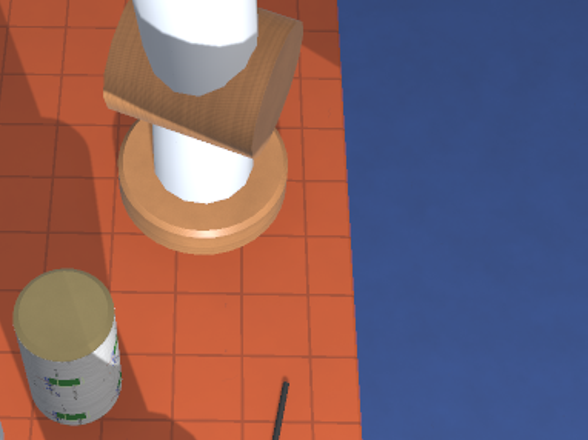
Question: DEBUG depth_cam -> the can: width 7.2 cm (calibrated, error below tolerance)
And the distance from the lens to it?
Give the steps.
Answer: Real size ≈ 7.2 cm, as given
Endpoints: (22, 354), (116, 339)
Size in the image = √((116 - 22)² + (354 - 339)²) = 95 px
Focal length ≈ 1330 px
Distance = focal length · real size / size in the image = 1330 · 7.2 / 95 = 100.8 cm
